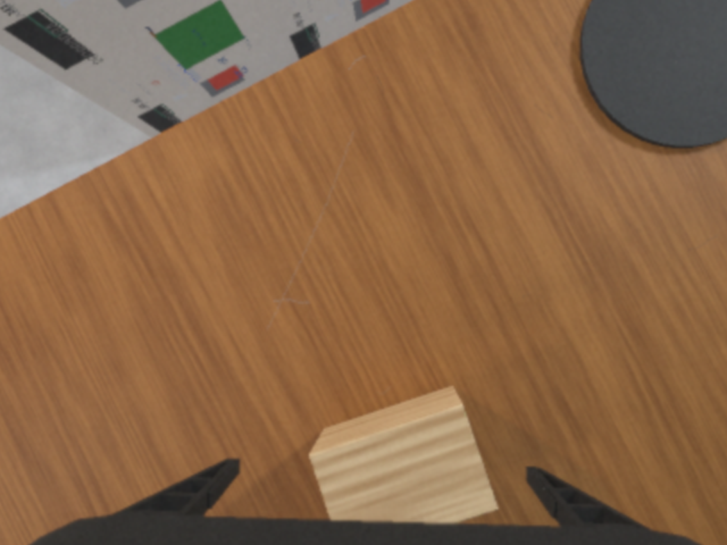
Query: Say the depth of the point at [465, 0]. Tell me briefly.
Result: The camera is 233 mm from the point at [465, 0].
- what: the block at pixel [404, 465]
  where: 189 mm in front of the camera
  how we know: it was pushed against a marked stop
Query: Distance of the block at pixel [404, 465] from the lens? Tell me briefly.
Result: 189 mm from the camera.
